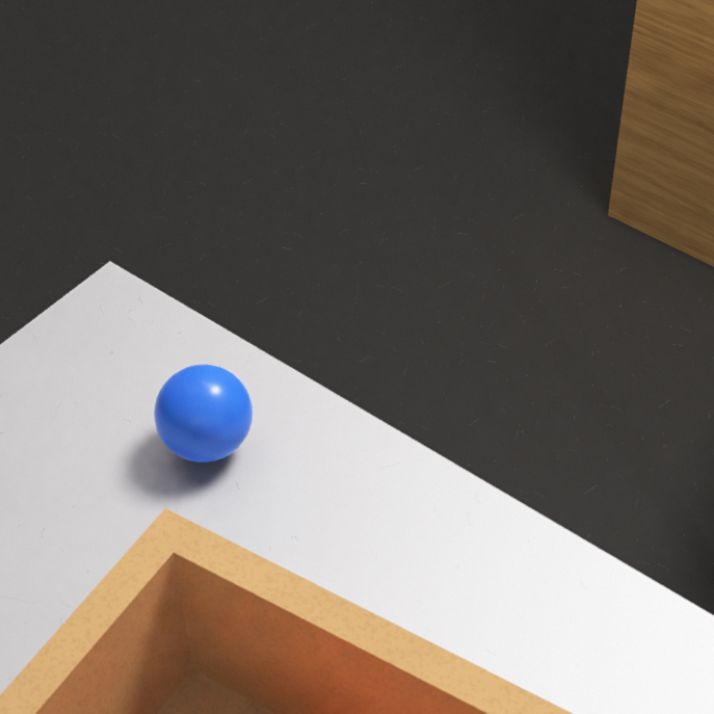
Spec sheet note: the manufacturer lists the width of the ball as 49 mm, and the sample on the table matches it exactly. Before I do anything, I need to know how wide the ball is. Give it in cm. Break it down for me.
Actual size = 4.9 cm (your figure)
So the width is 4.9 cm.
